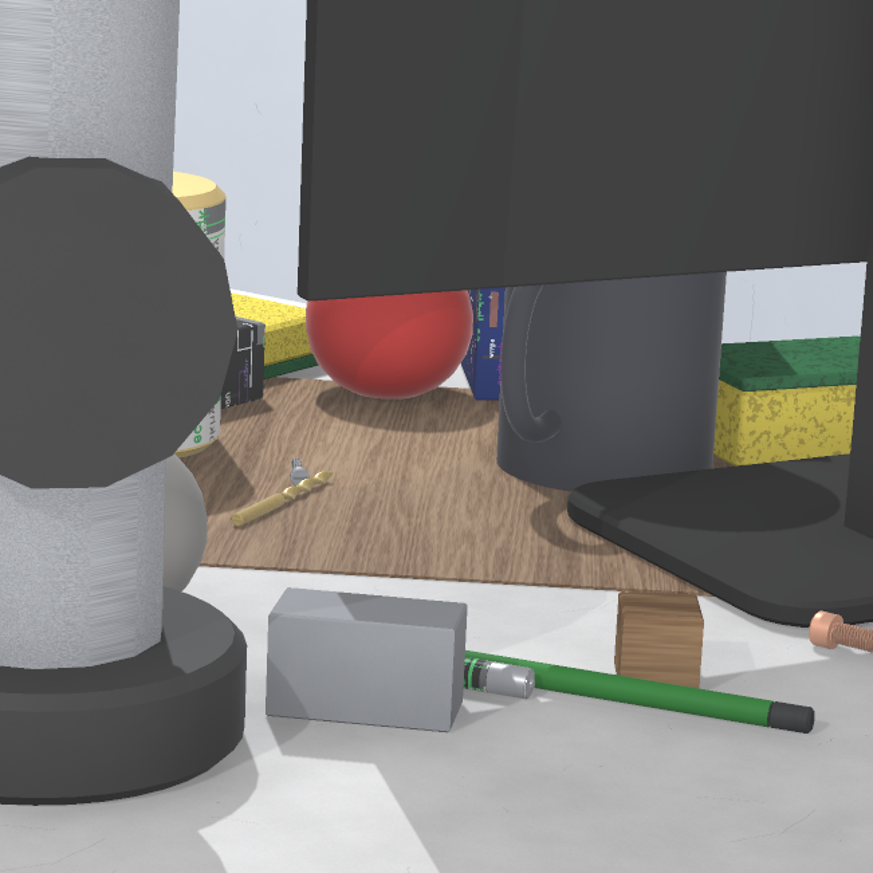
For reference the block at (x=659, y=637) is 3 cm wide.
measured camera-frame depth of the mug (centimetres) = 130
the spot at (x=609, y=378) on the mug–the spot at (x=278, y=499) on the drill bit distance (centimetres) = 15
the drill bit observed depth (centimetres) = 126
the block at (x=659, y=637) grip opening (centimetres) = 3
